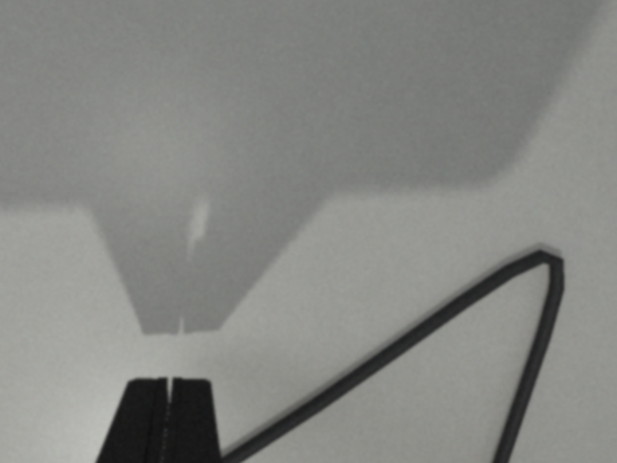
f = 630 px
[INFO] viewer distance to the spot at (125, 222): 13 cm
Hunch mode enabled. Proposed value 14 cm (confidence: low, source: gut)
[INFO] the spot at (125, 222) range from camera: 13 cm
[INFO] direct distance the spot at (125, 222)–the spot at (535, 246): 9.2 cm
